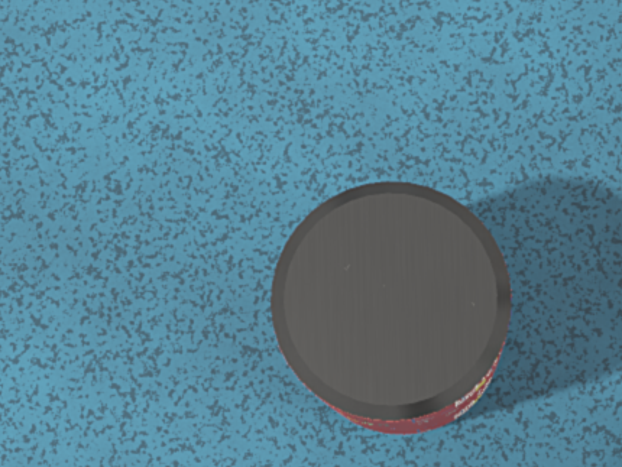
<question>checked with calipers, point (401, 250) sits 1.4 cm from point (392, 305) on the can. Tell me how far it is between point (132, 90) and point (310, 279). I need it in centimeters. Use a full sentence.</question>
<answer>Between point (132, 90) and point (310, 279), the distance is 14.8 cm.</answer>
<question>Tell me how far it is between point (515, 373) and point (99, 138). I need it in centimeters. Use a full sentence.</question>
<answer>The 3D distance between point (515, 373) and point (99, 138) comes to 14.9 cm.</answer>
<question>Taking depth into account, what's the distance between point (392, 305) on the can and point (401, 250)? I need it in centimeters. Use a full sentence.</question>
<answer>The Euclidean distance from point (392, 305) on the can to point (401, 250) measures 1.4 cm.</answer>
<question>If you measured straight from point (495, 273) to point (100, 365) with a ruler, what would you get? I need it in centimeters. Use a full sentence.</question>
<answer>As the crow flies, point (495, 273) to point (100, 365) is 16.4 cm.</answer>
